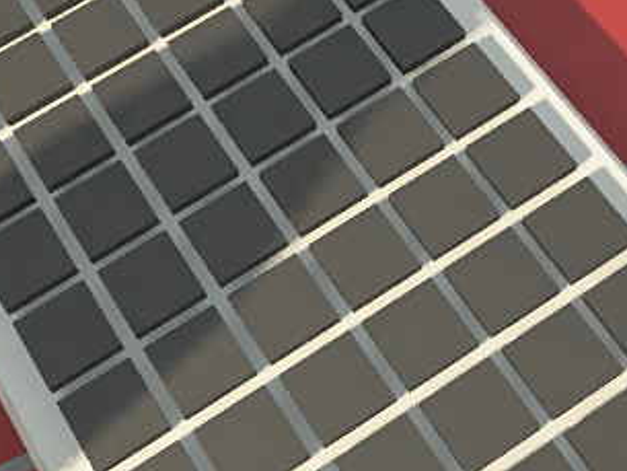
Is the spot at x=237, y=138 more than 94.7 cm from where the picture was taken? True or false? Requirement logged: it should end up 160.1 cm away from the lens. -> False.
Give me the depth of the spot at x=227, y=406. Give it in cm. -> 22.7 cm.
